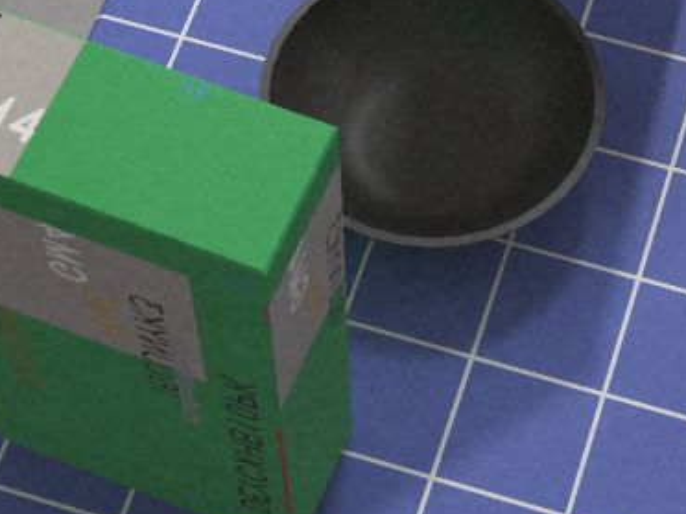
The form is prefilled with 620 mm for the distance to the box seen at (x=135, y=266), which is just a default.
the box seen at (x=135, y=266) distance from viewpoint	508 mm
